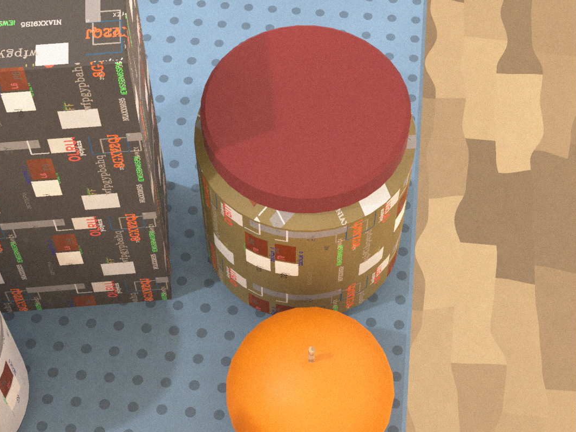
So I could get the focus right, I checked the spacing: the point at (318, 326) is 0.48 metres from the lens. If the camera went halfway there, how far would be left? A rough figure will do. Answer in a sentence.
Going by the figure you gave, it's 0.24 metres.
